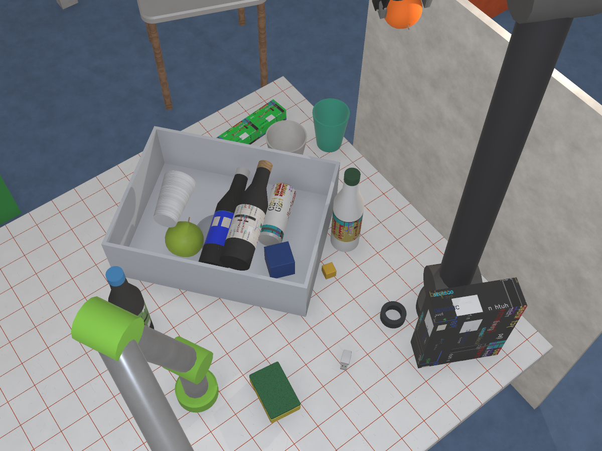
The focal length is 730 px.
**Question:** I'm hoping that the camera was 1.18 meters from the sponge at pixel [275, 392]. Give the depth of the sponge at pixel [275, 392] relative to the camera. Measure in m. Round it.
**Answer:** 1.33

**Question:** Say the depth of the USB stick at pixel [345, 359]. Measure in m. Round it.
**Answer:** 1.39

